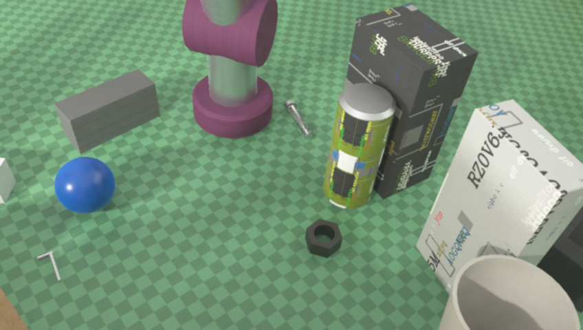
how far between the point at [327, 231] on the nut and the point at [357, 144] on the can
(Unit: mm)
100
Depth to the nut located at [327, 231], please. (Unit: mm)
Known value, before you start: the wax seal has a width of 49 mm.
514
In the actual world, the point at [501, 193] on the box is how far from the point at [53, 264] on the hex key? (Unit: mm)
395
